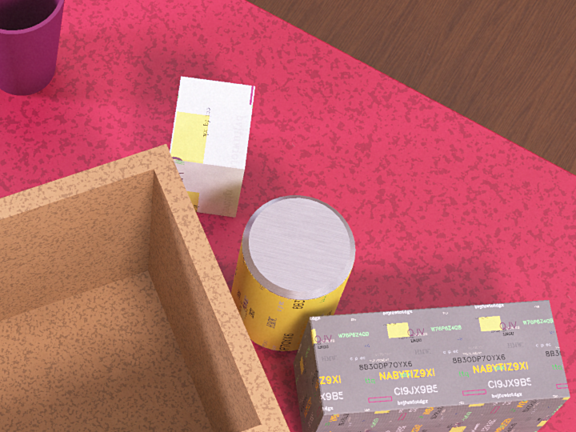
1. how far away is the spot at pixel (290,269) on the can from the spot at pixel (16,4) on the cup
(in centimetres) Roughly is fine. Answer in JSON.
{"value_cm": 31}
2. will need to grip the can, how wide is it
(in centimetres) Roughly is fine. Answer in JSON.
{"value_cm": 7}
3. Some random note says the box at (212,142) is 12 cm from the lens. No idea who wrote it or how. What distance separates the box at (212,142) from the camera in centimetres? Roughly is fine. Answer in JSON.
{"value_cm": 100}
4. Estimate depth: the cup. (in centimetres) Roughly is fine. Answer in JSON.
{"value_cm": 109}
